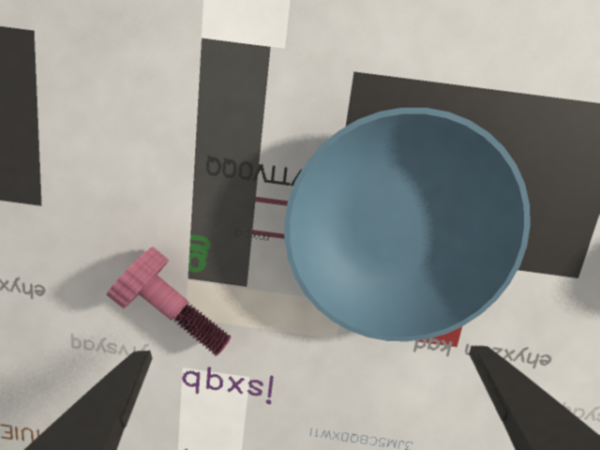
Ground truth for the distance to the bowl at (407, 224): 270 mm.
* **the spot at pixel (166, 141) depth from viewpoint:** 268 mm
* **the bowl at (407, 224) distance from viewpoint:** 270 mm
